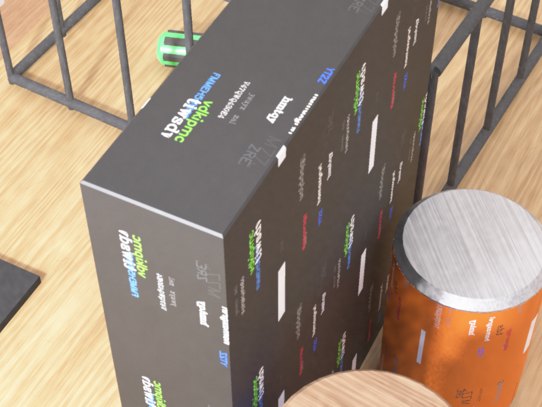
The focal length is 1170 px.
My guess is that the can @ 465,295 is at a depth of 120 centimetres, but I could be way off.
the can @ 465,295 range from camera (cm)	52
